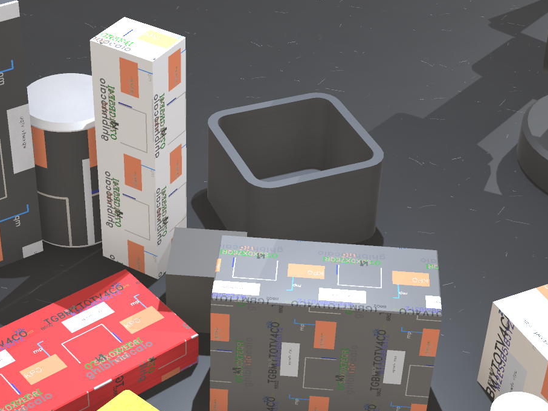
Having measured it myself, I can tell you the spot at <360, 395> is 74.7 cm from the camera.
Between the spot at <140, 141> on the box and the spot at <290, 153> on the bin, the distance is 19.6 cm.
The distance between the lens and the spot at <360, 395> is 74.7 cm.
